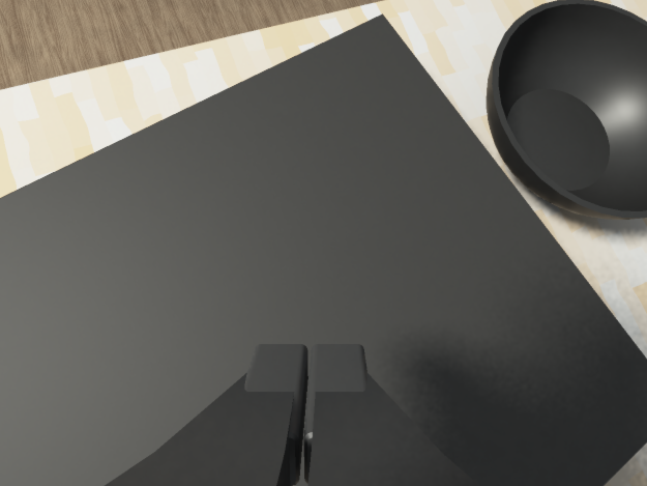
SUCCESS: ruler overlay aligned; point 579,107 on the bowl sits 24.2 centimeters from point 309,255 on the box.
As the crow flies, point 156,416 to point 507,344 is 16.2 centimeters.
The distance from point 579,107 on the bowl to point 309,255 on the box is 24.2 centimeters.
